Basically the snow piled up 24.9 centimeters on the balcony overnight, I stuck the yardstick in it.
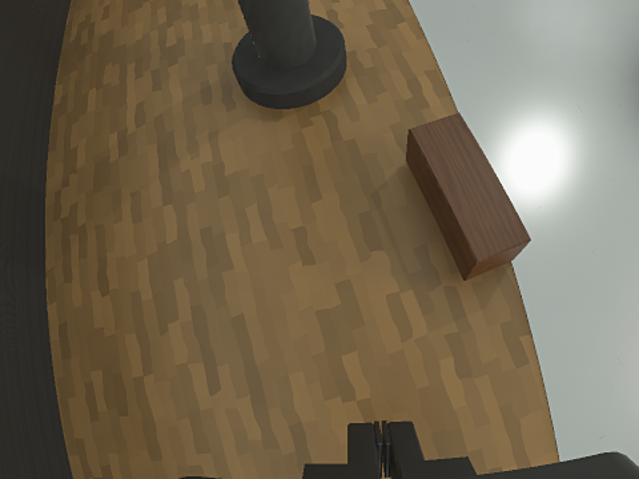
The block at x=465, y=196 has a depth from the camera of 23.2 centimeters.
